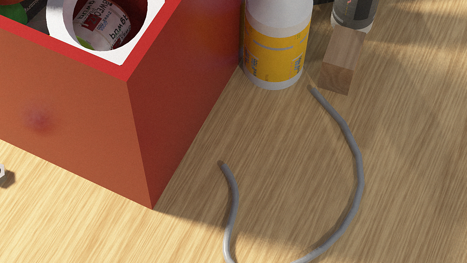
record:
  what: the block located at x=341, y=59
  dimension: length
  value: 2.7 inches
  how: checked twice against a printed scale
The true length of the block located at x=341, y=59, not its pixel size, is 2.7 inches.
